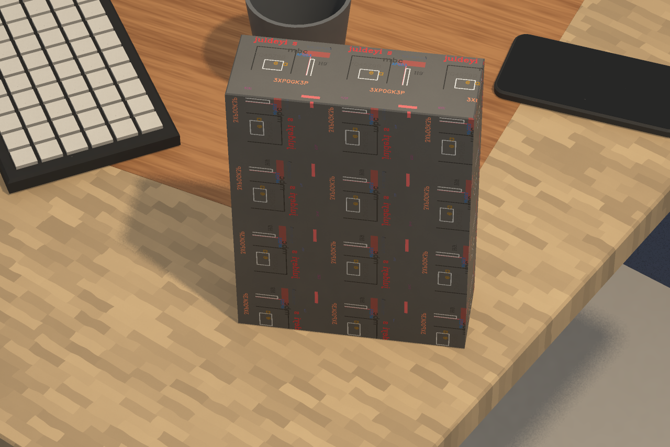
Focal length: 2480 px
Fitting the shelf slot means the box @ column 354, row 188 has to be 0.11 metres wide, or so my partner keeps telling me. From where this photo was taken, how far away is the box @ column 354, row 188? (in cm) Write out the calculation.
Real size: about 16.1 cm
Opposite edges: (230, 179), (478, 203)
Size in pixels = sqrt((478 - 230)^2 + (203 - 179)^2) = 249 px
Distance from the camera = focal length * real size / size in pixels = 2480 * 16.1 / 249 = 160.4 cm
